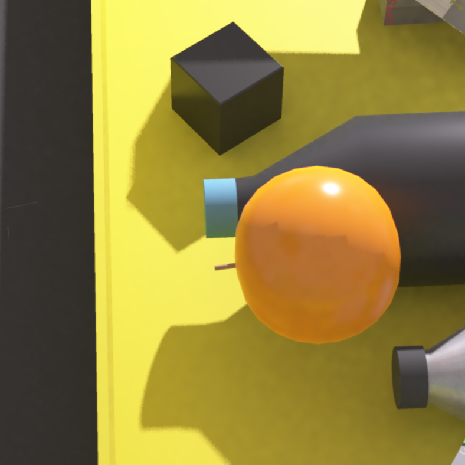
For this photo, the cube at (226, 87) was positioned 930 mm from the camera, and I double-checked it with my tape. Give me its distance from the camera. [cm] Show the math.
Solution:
Distance ≈ 93.0 cm (from the question)
There's nothing to calculate: the depth is 93.0 cm.
